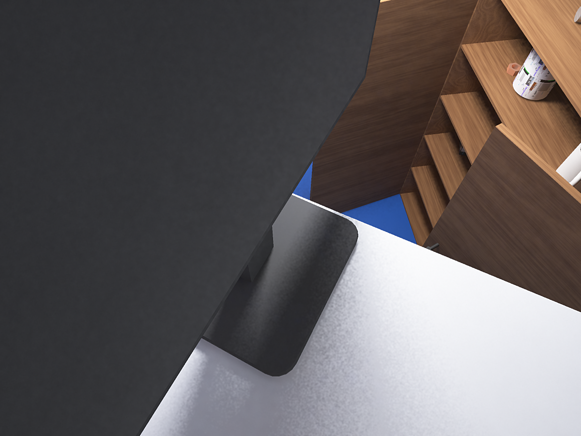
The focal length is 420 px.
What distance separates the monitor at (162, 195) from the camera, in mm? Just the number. 225
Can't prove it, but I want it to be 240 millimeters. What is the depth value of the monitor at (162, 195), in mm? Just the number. 225
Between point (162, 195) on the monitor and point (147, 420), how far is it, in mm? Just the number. 224
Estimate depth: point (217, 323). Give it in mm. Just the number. 480
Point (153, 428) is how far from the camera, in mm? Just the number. 435
